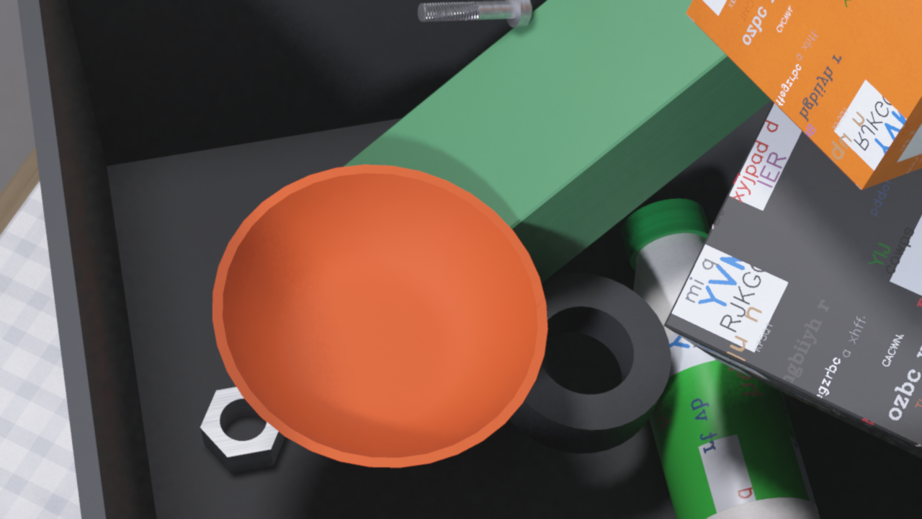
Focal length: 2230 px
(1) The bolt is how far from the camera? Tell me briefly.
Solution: Estimated at 70.2 centimeters.
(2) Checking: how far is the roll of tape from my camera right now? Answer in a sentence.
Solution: It's roughly 72.7 centimeters from the lens.
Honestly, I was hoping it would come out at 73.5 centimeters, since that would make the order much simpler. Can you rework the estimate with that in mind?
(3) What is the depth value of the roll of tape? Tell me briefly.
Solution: Close to 72.7 centimeters.
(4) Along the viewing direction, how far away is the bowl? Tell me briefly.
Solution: 68.6 centimeters from the camera.
